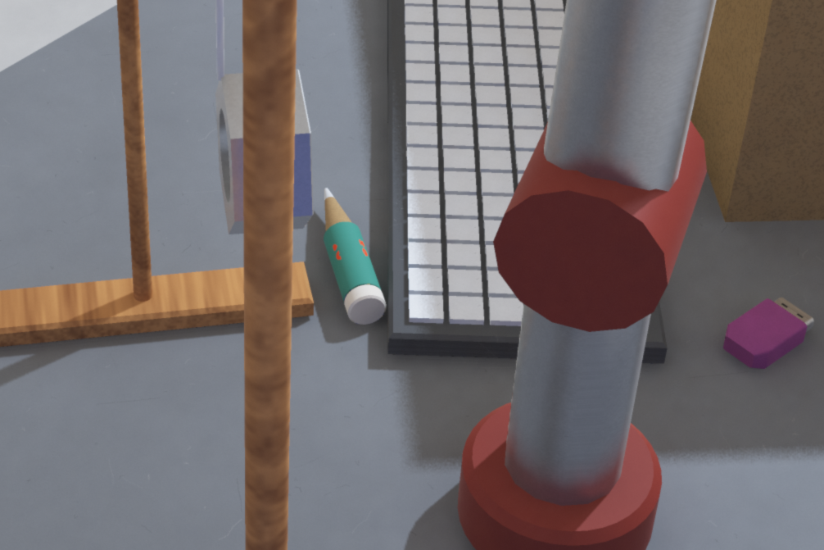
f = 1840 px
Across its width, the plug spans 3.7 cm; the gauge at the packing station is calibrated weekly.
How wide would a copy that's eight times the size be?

29.6 cm

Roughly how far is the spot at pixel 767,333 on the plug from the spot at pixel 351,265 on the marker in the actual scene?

About 27.1 cm

